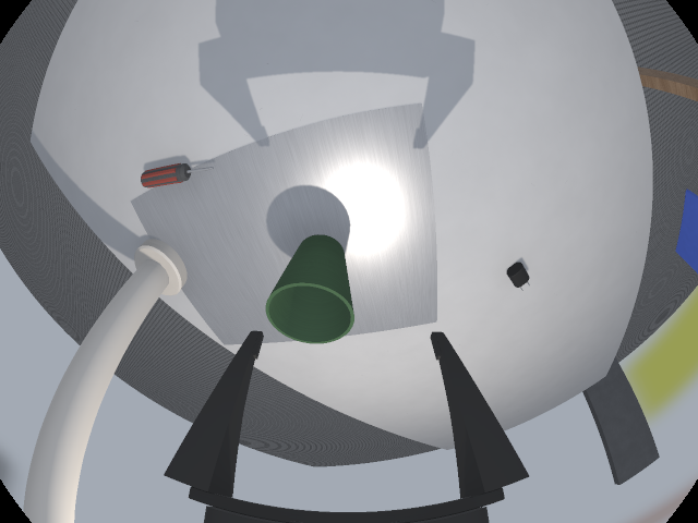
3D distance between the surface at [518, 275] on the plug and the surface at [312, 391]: 45.2 centimetres
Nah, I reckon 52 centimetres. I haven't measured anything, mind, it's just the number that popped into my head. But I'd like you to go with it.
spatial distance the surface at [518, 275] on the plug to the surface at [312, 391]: 45.2 centimetres
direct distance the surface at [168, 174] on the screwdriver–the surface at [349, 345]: 34.6 centimetres
